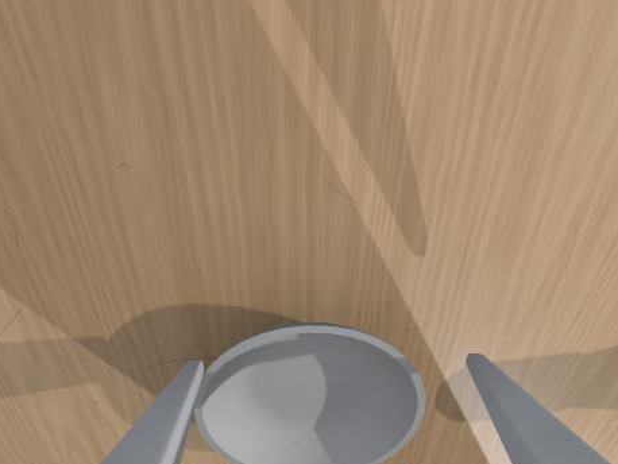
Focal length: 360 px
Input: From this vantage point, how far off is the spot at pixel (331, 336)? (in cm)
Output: about 13.5 cm
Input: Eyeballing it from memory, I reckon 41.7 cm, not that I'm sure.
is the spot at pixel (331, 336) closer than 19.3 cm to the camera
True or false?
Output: true
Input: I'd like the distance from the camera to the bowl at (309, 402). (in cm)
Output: about 15.1 cm
